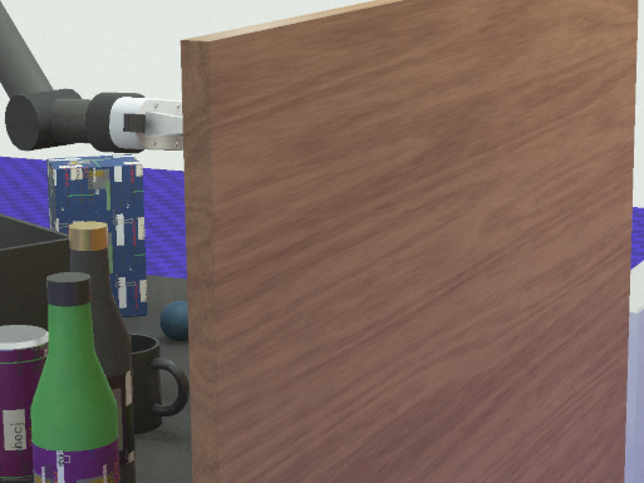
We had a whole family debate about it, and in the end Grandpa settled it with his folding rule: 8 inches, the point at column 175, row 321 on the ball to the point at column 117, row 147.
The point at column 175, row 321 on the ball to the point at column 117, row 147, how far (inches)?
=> 8 inches
